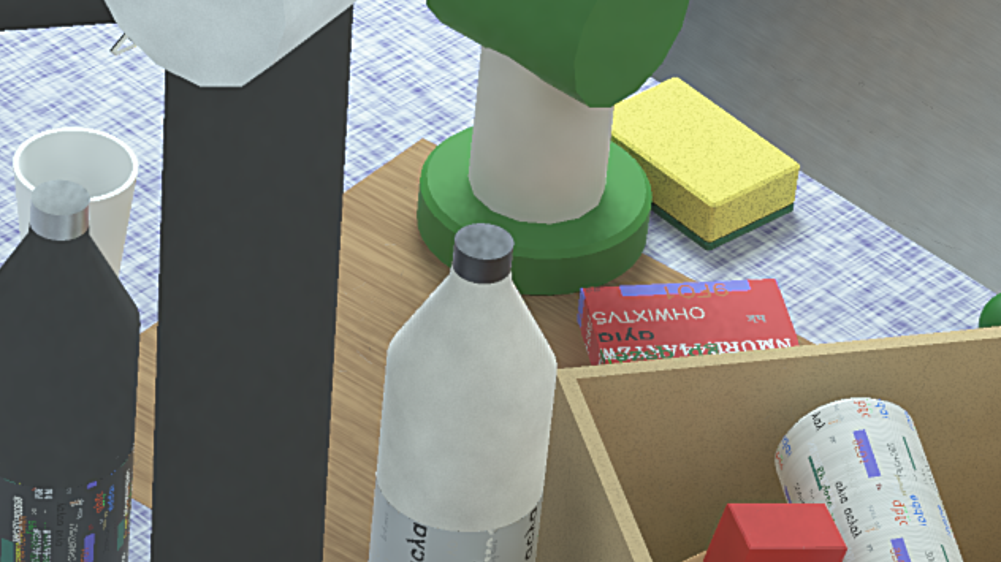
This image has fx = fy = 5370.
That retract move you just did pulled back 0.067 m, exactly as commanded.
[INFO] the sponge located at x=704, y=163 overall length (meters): 0.12
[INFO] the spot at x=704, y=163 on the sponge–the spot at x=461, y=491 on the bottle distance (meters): 0.54
